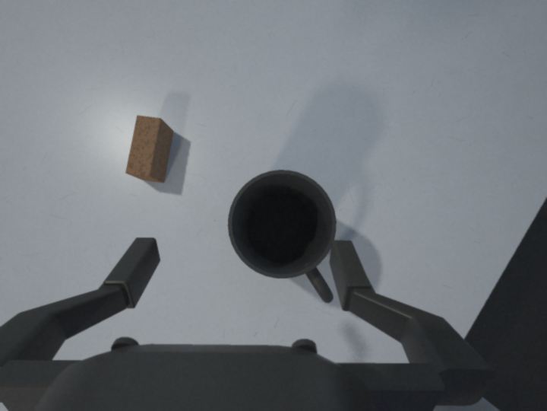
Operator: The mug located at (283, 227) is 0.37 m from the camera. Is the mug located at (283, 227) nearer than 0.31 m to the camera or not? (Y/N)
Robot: N
